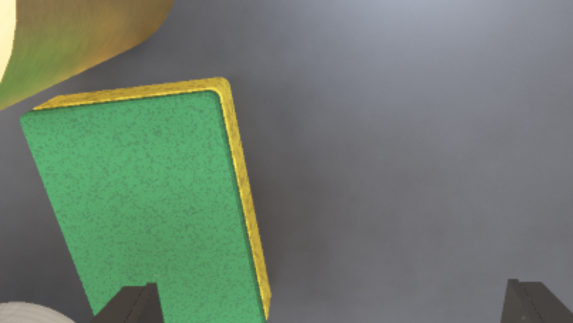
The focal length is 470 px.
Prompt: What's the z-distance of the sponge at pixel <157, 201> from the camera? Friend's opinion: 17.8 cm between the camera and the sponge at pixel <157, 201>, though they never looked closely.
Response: 18.8 cm.

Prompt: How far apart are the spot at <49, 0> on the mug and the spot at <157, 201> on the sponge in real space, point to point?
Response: 10.4 cm.

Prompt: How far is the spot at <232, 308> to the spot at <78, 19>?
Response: 13.8 cm.

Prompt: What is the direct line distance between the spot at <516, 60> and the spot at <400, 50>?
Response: 4.8 cm.

